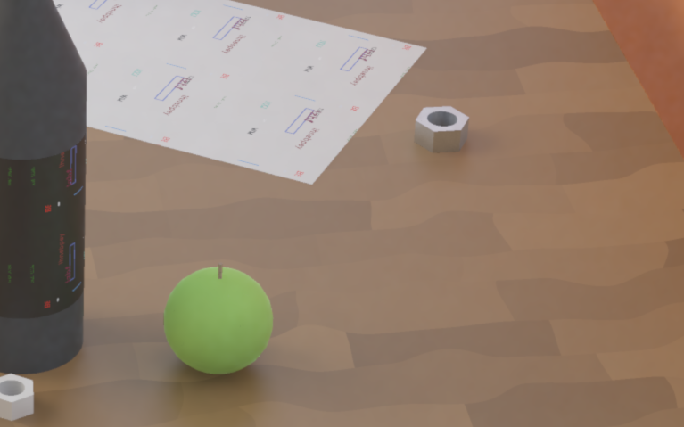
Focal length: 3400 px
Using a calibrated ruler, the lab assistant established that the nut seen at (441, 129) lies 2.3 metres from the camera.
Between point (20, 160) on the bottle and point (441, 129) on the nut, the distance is 0.41 metres.
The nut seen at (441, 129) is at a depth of 2.3 metres.
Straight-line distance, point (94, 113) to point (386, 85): 0.21 metres.
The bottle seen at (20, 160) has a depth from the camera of 1.98 metres.
